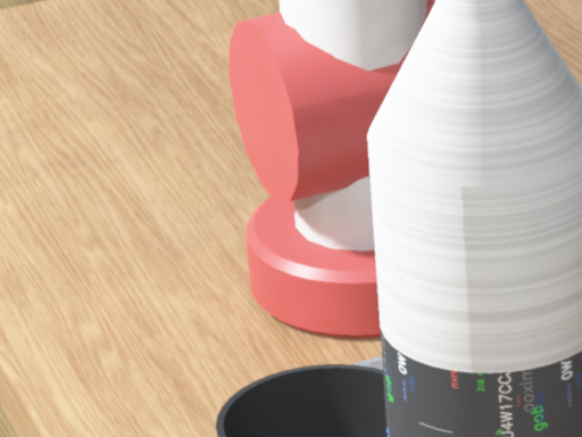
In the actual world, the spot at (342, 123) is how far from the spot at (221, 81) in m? approx. 0.31 meters
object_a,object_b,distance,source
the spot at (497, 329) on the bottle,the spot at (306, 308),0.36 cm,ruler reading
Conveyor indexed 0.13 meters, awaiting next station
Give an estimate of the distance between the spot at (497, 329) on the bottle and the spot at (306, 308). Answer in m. I think there's been a mix-up: it looks like 0.36 meters, not 0.36 cm.
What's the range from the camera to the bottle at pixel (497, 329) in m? approx. 1.44 meters
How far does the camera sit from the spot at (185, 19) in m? approx. 2.12 meters
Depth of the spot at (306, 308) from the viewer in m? approx. 1.79 meters
